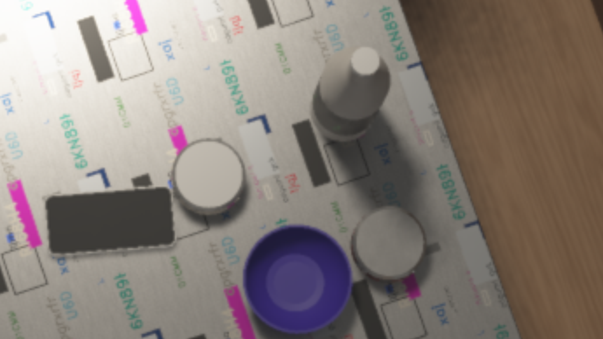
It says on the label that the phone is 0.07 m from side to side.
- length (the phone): 0.15 m
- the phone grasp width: 0.07 m
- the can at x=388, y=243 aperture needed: 0.09 m
